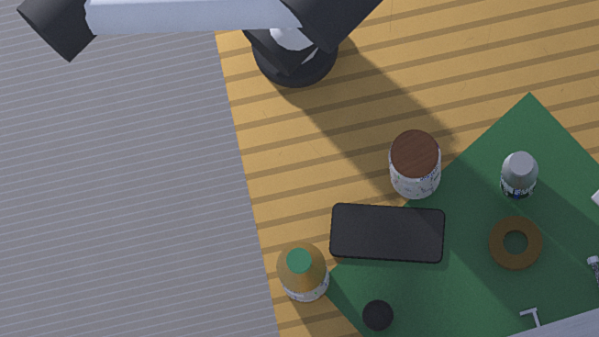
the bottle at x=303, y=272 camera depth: 267 centimeters.
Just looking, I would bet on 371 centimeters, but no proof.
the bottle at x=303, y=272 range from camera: 267 centimeters.
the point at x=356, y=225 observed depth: 282 centimeters.
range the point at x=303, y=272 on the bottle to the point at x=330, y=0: 43 centimeters.
